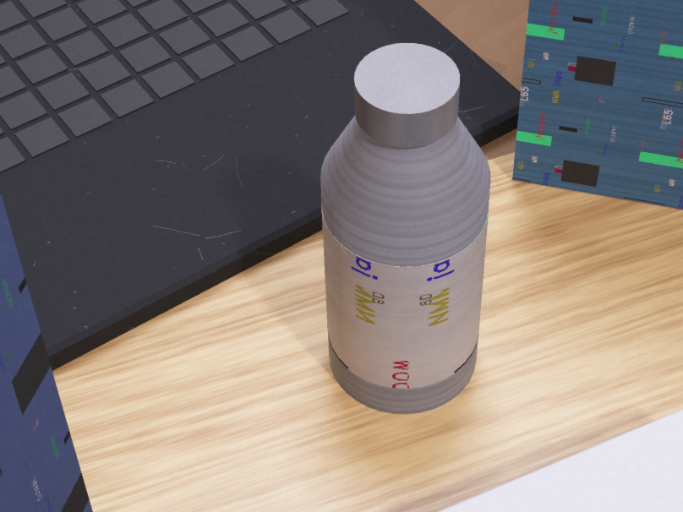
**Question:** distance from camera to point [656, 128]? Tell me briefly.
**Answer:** Approximately 0.518 metres.

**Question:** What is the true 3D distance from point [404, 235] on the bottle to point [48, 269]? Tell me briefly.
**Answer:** approx 0.159 metres

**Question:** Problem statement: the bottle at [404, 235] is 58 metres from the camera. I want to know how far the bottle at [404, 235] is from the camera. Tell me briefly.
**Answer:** It looks closer to 0.419 metres, so I'd double-check that 58 metres.

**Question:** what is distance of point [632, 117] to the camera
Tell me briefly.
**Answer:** About 0.517 metres from the camera.

